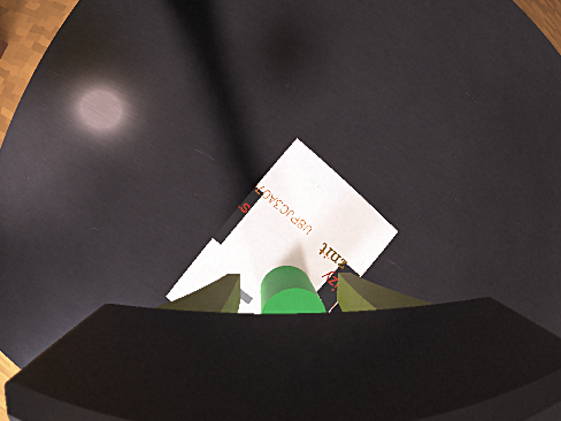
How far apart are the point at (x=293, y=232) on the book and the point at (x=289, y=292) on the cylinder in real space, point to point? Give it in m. 0.069
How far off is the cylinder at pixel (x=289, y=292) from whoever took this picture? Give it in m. 0.201
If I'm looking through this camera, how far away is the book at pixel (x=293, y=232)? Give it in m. 0.259
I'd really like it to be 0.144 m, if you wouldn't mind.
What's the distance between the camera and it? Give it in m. 0.259
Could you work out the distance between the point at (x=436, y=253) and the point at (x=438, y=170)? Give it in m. 0.088
